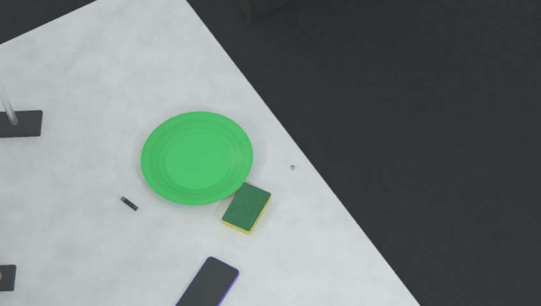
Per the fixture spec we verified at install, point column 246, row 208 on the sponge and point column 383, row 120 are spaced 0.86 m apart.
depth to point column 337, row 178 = 2.35 m
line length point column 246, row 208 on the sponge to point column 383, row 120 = 0.86 m
